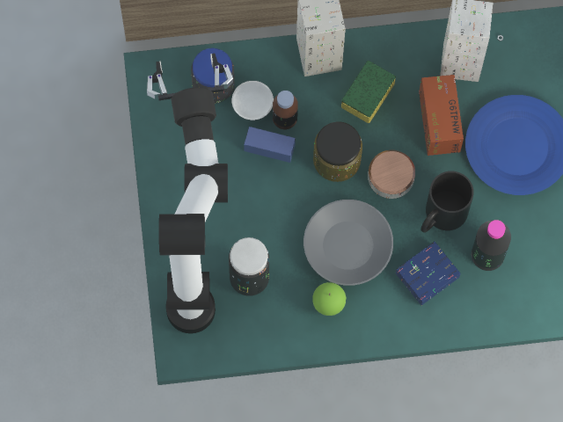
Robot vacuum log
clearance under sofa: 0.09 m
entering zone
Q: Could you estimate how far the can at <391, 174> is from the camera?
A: roughly 4.15 m
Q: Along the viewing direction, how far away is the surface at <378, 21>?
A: roughly 5.18 m
